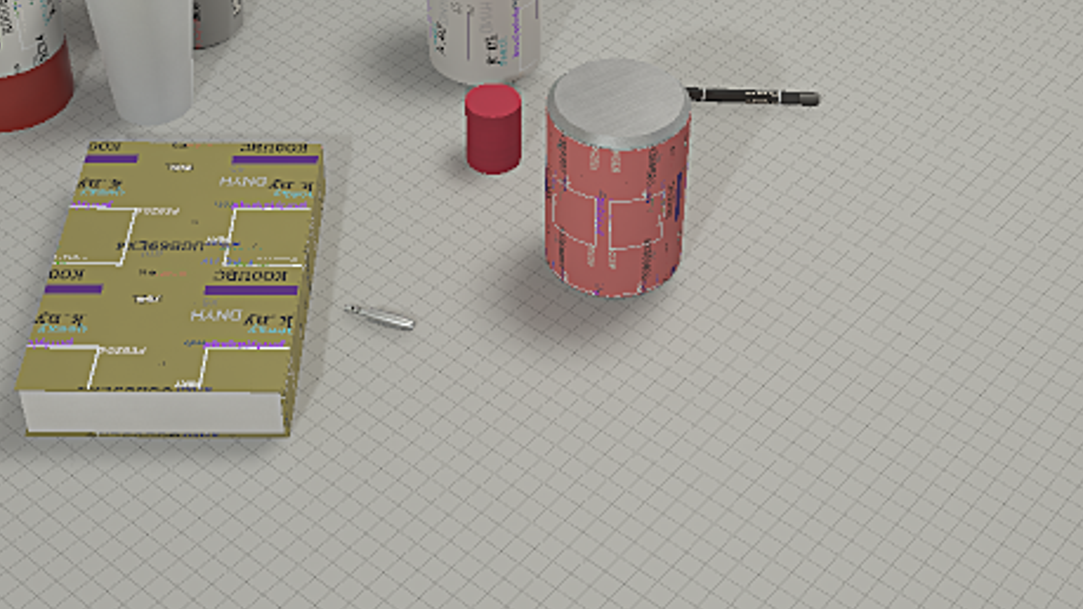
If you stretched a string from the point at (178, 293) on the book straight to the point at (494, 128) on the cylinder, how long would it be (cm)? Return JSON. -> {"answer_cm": 20.6}
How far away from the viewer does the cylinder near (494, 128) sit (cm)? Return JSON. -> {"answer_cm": 105.2}
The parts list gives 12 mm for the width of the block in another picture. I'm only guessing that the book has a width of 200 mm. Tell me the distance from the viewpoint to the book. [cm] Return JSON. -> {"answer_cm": 94.5}
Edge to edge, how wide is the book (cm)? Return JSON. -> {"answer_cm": 13.3}
